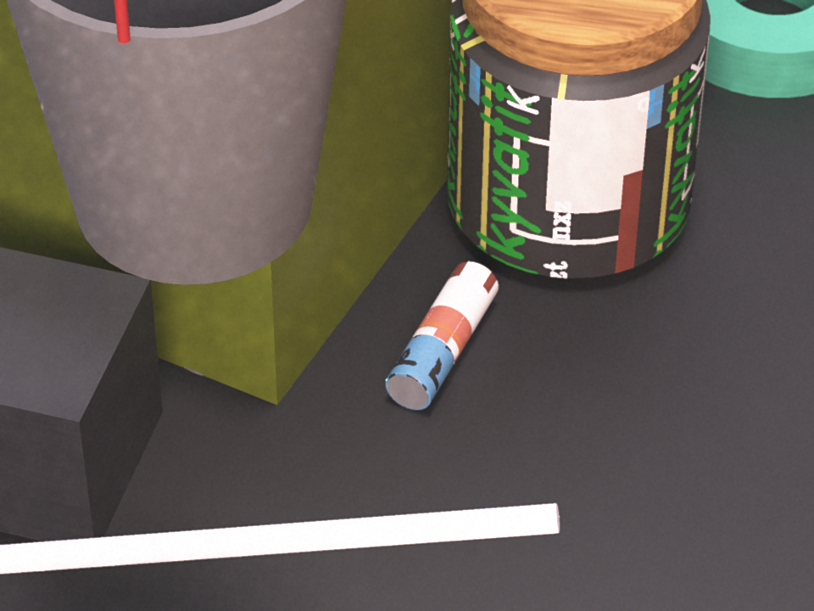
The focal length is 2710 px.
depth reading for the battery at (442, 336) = 78.3 cm
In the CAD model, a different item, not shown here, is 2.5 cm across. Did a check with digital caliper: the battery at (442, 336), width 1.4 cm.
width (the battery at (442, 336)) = 1.4 cm
